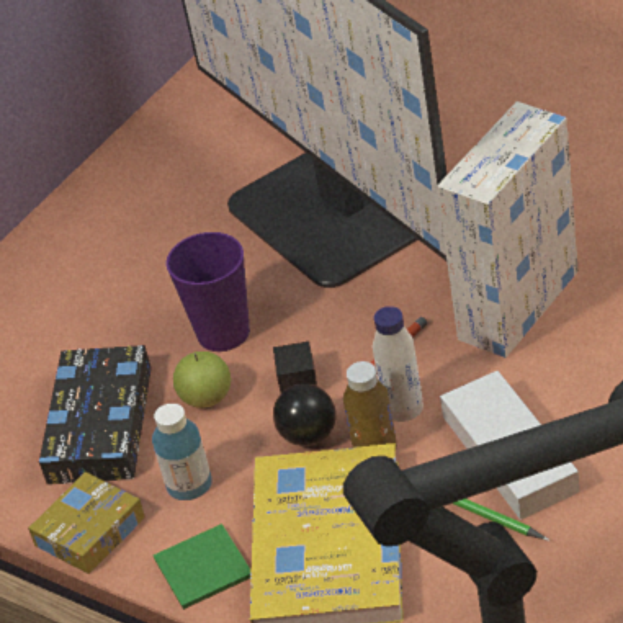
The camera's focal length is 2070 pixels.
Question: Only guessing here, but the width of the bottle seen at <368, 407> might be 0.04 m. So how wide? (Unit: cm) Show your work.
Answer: Distance ~ 211.6 cm
Endpoints: (345, 410), (388, 402)
Span in the image = sqrt((388 - 345)**2 + (410 - 402)**2) = 44 px
True span = distance * span in the image / focal length = 211.6 * 44 / 2070 = 4.5 cm
